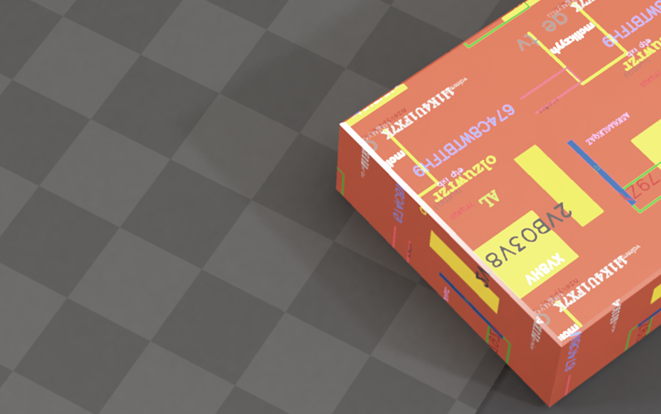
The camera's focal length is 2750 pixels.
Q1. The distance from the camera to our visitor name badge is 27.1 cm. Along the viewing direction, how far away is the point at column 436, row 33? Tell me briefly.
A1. It's about 64.7 cm away.

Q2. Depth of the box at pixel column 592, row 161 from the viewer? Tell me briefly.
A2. Somewhere near 59.6 cm.

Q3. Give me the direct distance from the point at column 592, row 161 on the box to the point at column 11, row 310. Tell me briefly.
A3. About 13.1 cm, straight-line.

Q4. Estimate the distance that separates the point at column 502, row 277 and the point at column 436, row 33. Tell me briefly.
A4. approx 8.9 cm

